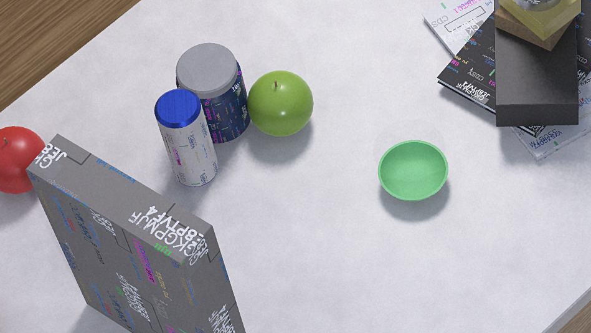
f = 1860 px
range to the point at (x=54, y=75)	2.3m
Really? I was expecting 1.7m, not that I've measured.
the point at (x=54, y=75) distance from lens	2.3m
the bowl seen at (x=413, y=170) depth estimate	2.1m
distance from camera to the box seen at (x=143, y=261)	1.8m
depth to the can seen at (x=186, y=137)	2.1m
